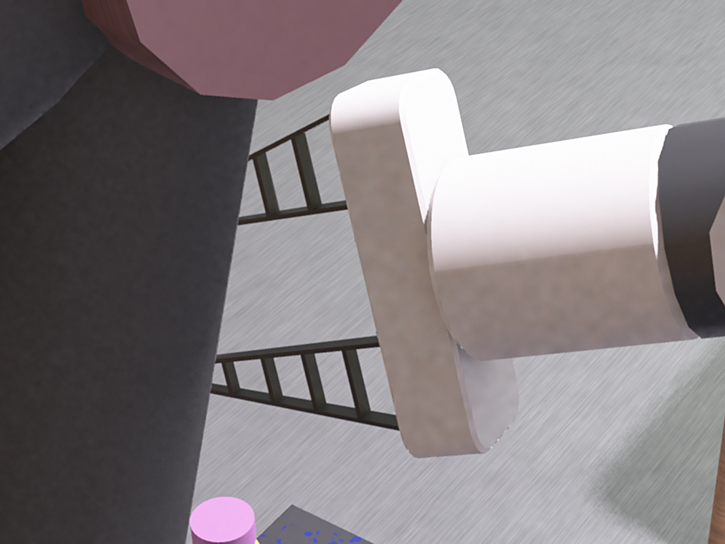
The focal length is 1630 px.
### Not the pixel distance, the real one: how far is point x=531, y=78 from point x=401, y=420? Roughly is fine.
Close to 212 centimeters.

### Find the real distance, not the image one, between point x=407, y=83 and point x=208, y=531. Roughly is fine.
Around 30 centimeters, point to point.

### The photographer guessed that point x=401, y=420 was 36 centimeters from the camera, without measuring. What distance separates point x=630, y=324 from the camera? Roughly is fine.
Roughly 51 centimeters from the viewpoint.

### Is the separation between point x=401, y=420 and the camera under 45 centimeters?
No.

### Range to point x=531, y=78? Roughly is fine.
Estimated at 264 centimeters.

